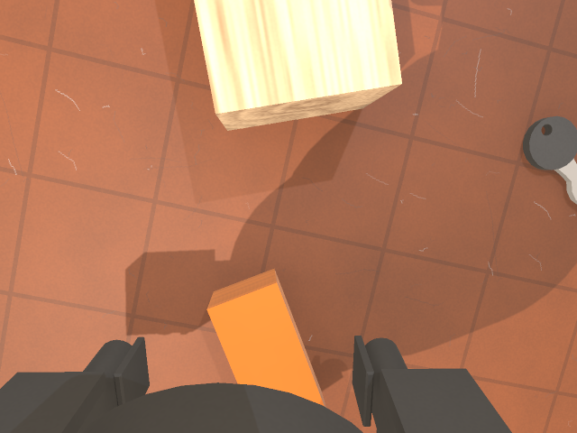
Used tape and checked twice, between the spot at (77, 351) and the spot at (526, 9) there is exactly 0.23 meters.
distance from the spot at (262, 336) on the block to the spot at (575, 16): 0.18 meters.
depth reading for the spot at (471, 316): 0.169 meters.
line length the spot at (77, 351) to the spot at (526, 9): 0.23 meters.
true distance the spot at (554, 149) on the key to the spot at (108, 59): 0.181 meters.
